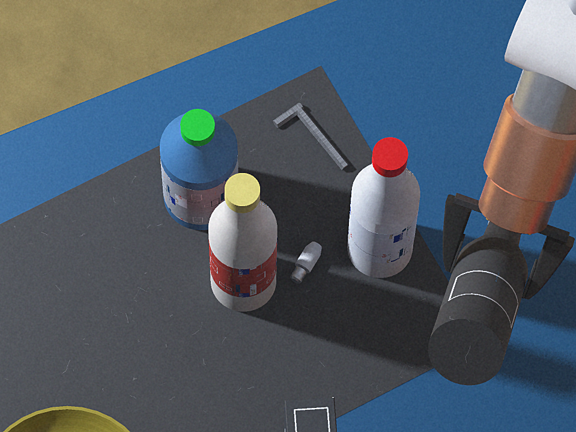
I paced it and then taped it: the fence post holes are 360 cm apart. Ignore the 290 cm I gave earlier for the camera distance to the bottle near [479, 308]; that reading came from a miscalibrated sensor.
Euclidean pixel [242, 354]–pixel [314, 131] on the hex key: 22 cm.
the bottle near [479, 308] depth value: 235 cm.
